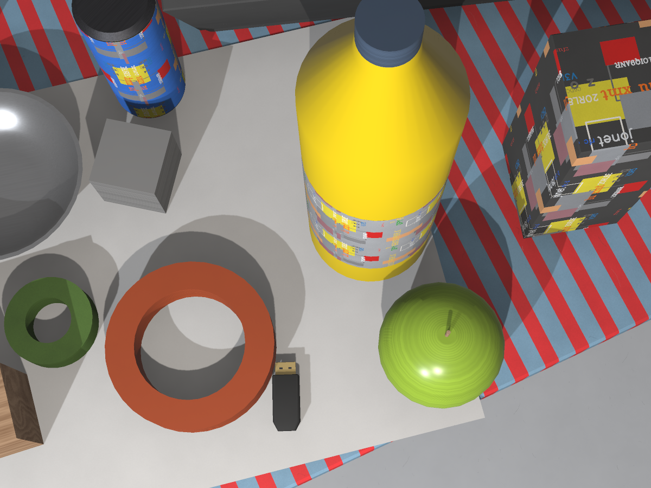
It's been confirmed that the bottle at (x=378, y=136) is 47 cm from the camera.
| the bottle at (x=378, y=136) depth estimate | 47 cm |
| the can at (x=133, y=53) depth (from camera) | 64.2 cm |
